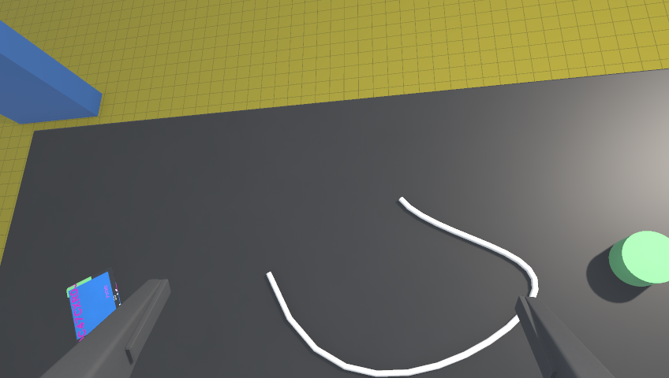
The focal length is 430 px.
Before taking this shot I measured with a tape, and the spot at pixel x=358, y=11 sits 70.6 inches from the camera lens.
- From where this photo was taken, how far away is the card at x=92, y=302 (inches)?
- 21.6 inches
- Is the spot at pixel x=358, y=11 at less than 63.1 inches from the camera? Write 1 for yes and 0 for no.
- 0
